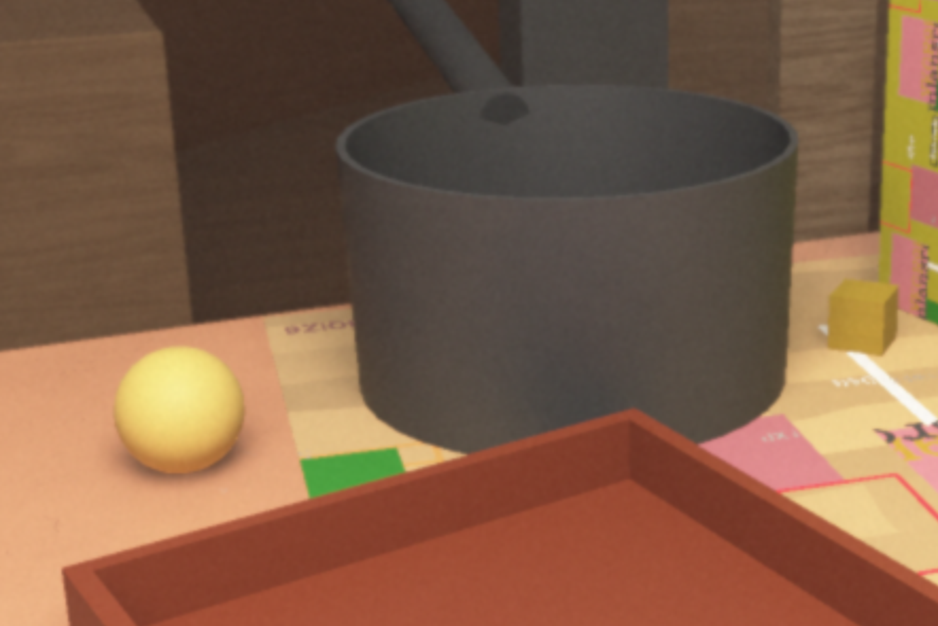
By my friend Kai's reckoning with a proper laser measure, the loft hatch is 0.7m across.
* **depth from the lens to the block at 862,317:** 0.679m
